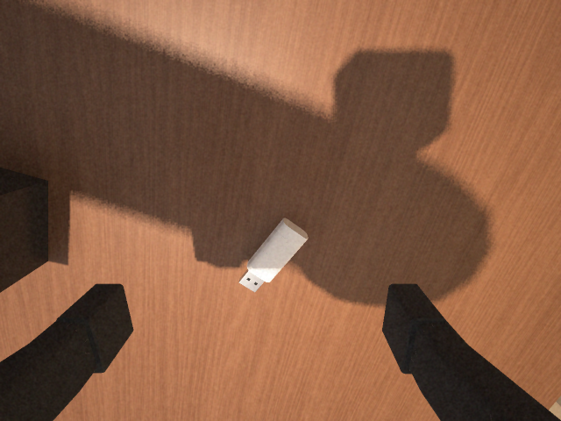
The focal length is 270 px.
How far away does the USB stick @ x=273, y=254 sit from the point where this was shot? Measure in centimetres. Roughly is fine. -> It's about 15 cm away.
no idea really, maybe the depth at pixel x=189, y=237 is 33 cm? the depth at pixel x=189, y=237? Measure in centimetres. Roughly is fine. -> About 16 cm.
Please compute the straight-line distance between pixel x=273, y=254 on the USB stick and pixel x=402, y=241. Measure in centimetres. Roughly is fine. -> My estimate is 8 cm.
